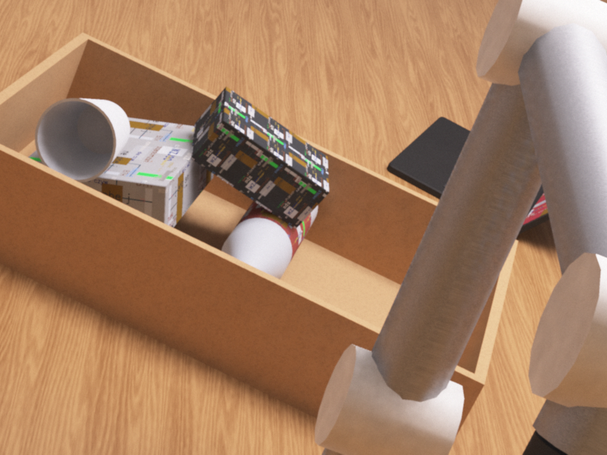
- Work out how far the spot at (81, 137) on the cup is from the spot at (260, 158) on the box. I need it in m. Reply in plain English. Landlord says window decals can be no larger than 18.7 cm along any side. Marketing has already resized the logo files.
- roughly 0.2 meters
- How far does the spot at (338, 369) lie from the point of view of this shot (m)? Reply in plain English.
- Depth: 1.42 meters.
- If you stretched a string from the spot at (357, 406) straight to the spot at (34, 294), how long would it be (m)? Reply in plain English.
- 0.44 meters or so.
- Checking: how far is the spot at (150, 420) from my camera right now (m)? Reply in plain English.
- 1.53 meters from the camera.
